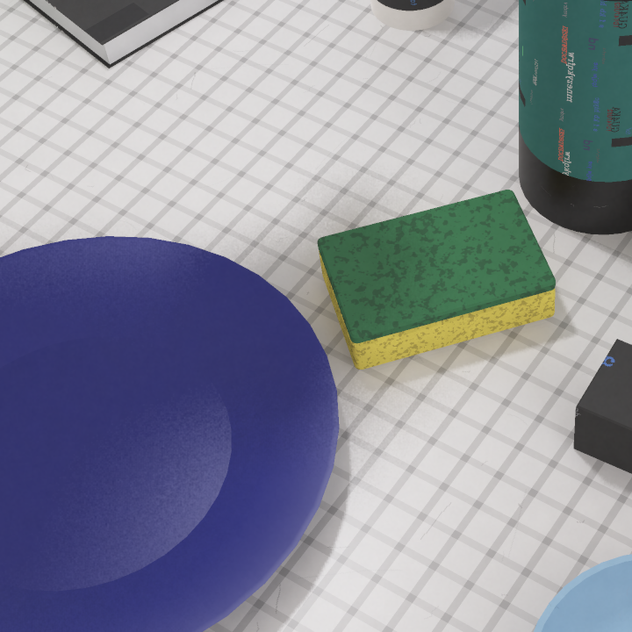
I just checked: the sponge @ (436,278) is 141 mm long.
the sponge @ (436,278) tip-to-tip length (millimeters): 141
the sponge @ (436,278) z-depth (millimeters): 963
